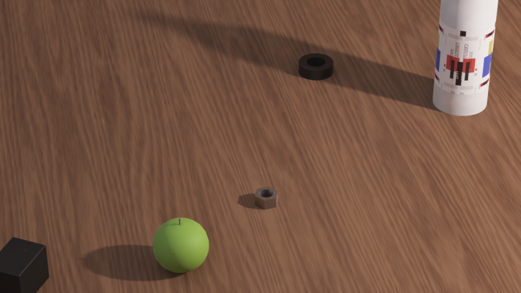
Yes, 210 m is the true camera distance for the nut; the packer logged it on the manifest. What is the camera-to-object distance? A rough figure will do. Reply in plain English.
Roughly 2 m. The 210 m figure must have the wrong number or unit.

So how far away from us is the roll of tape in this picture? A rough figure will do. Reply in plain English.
It's 2.3 m away.

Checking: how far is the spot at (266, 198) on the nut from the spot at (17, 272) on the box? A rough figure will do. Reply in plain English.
The distance is about 0.4 m.

